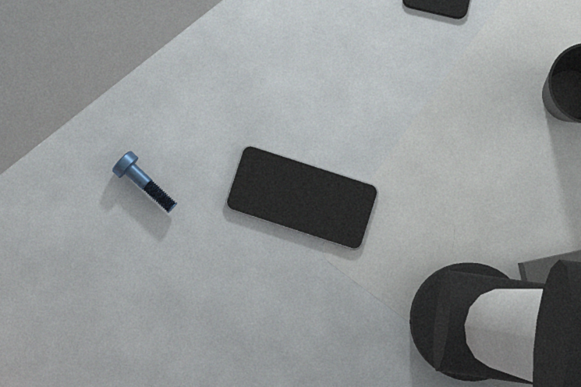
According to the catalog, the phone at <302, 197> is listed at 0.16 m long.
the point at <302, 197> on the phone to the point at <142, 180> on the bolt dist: 0.18 m.
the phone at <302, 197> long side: 0.16 m.
